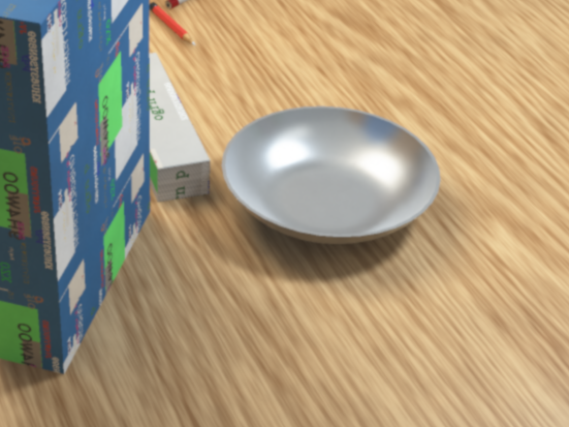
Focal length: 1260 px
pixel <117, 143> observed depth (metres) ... 0.94
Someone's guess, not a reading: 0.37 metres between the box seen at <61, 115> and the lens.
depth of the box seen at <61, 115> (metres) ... 0.8
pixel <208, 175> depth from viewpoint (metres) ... 1.08
